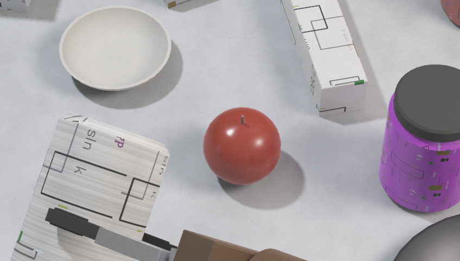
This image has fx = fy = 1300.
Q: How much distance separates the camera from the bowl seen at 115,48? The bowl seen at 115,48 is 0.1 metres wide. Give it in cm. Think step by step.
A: Actual size ≈ 10.0 cm, as given
Edge pixels: (59, 48), (170, 48)
Size in the image = 170 − 59 = 111 px
Depth = focal length × actual size ÷ size in the image = 1300 × 10.0 ÷ 111 = 117.1 cm
